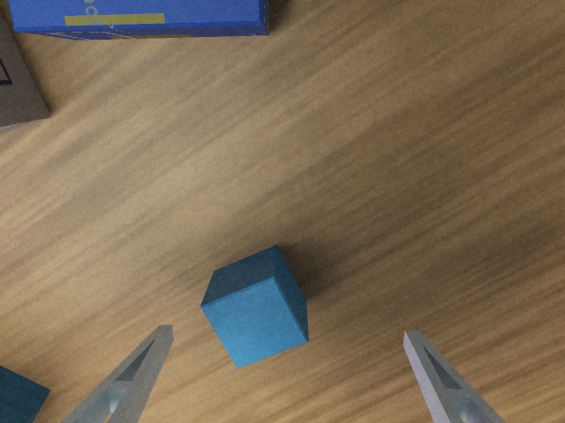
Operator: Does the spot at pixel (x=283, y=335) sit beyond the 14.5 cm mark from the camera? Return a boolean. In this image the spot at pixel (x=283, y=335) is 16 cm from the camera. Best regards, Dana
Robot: true
